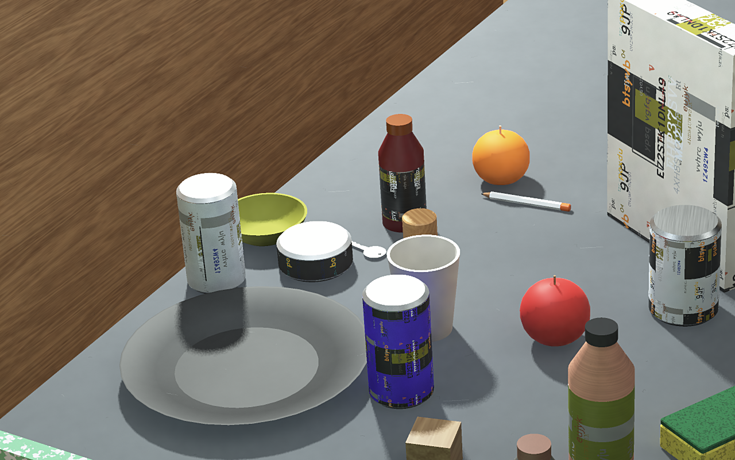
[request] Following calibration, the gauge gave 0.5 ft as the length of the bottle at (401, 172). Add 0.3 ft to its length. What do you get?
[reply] 0.8 ft
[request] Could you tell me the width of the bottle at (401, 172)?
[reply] 0.2 ft
